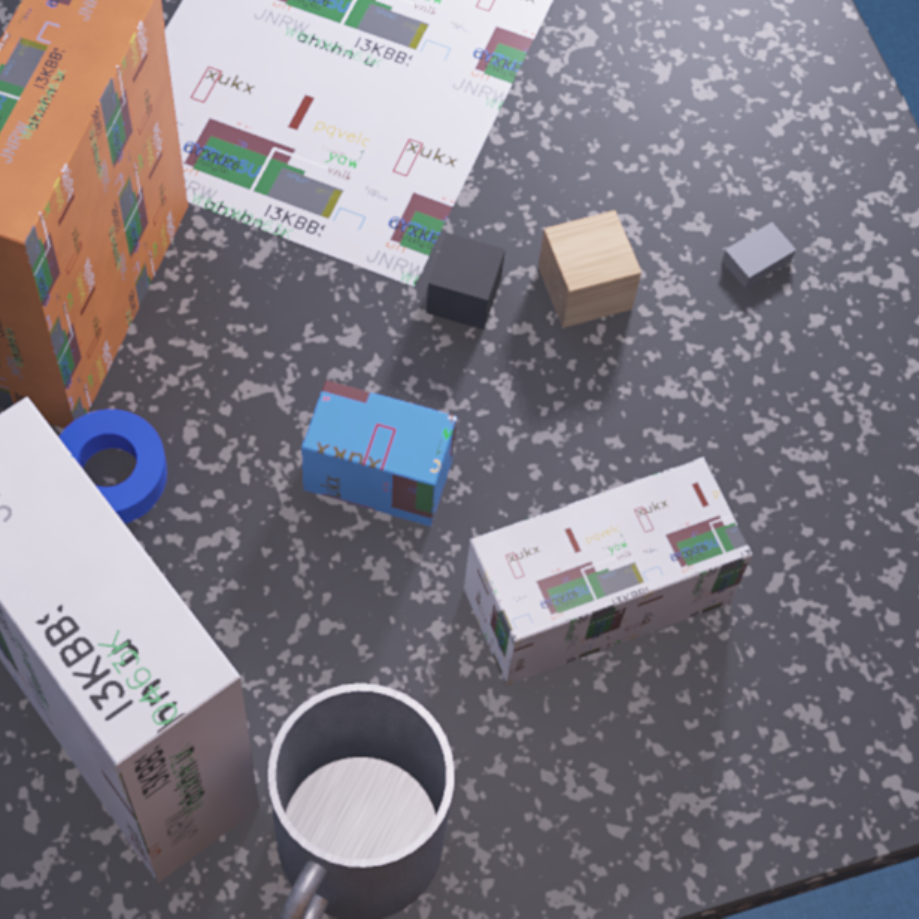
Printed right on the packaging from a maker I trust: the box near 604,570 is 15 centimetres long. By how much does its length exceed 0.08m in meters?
0.07

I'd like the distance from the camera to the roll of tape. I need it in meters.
1.167

